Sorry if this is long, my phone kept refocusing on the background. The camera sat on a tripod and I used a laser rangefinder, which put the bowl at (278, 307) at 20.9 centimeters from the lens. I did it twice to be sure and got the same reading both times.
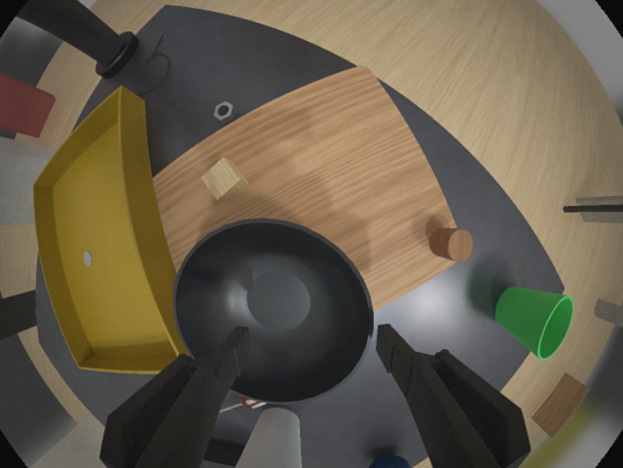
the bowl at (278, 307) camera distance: 20.9 centimeters
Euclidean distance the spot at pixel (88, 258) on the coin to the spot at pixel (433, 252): 43.9 centimeters
